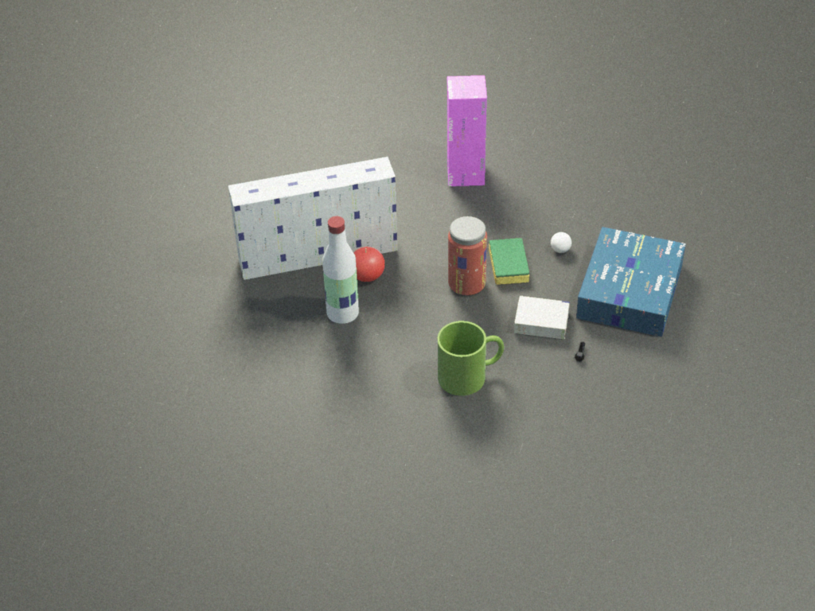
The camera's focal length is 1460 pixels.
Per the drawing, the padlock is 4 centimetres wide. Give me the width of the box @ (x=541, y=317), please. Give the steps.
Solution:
Depth: about 270.1 cm
Edge pixels: (516, 314), (567, 320)
Span in pixels = sqrt((567 - 516)^2 + (320 - 314)^2) = 51 px
Physical span = depth * span in pixels / focal length = 270.1 * 51 / 1460 = 9.4 cm
